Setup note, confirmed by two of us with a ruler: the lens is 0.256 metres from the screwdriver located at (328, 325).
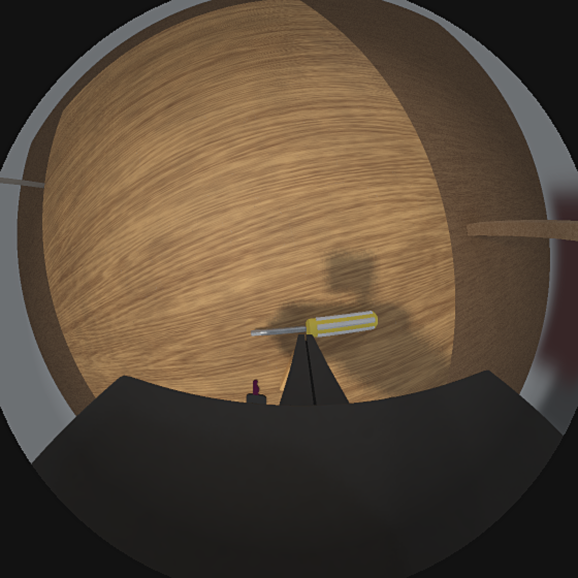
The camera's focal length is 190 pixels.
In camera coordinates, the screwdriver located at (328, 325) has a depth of 0.256 metres.
